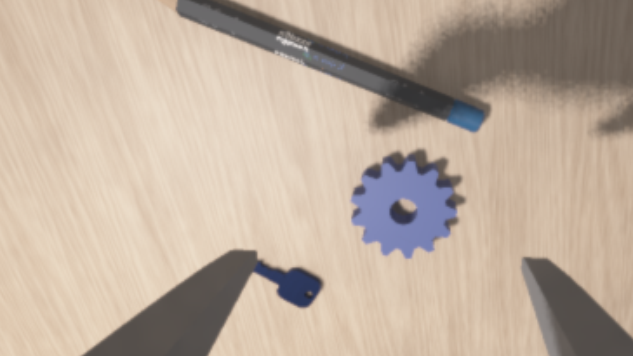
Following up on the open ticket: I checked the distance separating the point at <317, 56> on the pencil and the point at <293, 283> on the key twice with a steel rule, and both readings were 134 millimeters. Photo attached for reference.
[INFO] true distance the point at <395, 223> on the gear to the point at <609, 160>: 120 millimeters
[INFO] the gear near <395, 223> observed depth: 258 millimeters
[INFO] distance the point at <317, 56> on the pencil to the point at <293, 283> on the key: 134 millimeters
